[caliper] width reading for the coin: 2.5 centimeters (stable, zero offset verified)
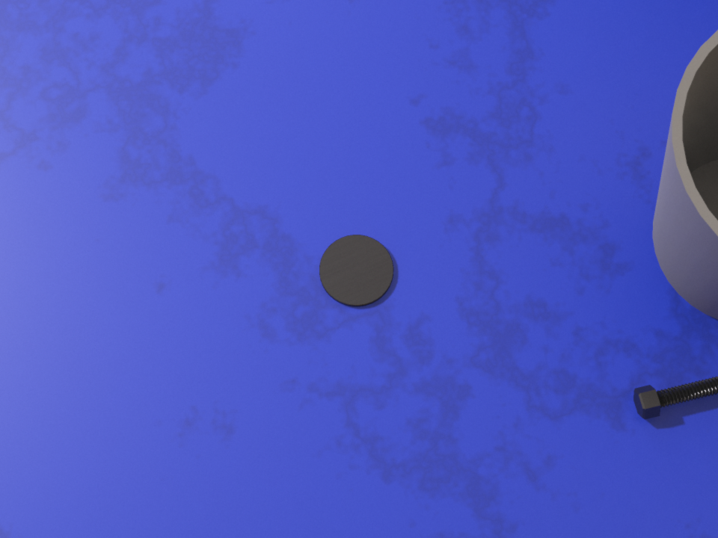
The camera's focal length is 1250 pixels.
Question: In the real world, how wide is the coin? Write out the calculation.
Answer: Physical size ≈ 2.5 cm (as stated)
No estimate is needed, so the answer is 2.5 cm.
